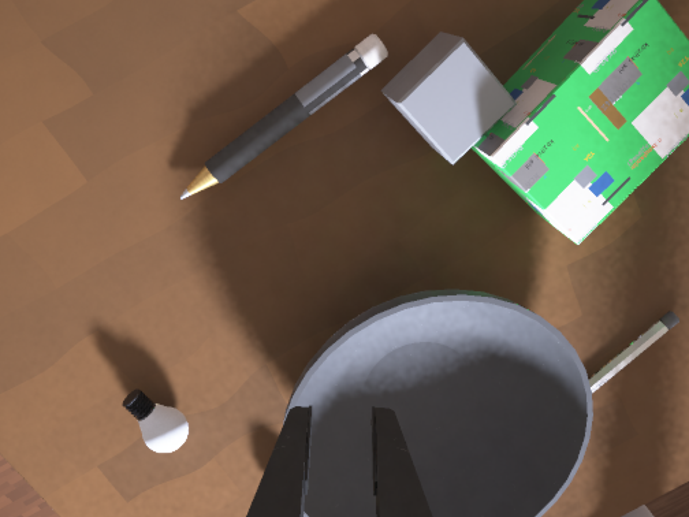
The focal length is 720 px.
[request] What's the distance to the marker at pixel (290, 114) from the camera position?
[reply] It's roughly 33.1cm from the lens.
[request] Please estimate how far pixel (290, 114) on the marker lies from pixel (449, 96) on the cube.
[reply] It comes to 7.3cm.
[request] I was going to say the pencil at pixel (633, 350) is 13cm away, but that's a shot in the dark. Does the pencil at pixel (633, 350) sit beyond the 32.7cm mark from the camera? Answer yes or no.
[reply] Yes
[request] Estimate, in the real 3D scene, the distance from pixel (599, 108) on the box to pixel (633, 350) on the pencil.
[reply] It comes to 16.5cm.
